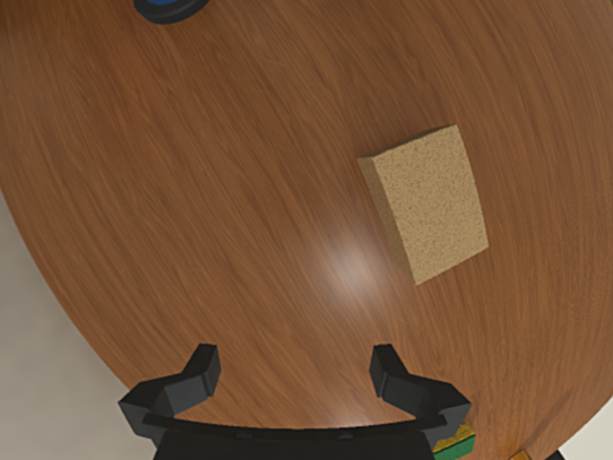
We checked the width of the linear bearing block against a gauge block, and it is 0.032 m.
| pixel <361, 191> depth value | 0.272 m. |
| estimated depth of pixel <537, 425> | 0.433 m. |
